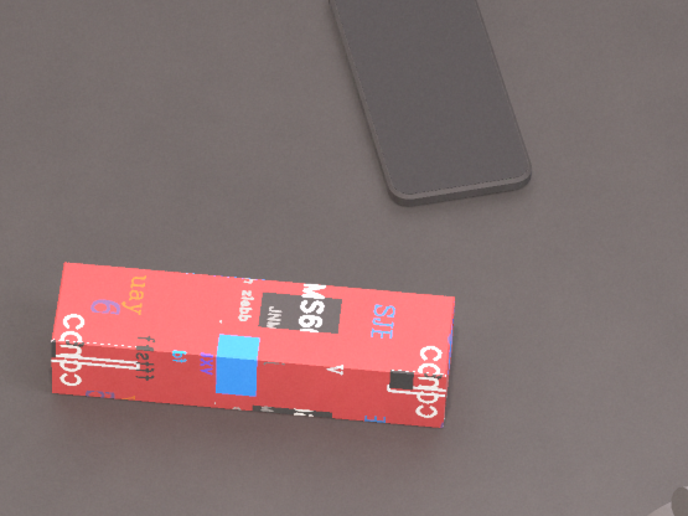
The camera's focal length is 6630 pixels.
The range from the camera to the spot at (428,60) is 3.3 m.
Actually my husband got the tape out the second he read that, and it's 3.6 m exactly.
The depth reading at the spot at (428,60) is 3.6 m.
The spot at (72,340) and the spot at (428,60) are 0.3 m apart.
